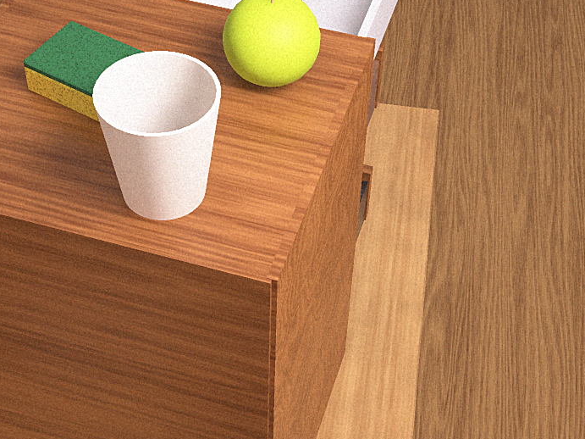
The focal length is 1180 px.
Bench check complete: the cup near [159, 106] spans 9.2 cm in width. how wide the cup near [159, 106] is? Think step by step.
True size ≈ 9.2 cm (as stated)
No estimate is needed, so the answer is 9.2 cm.
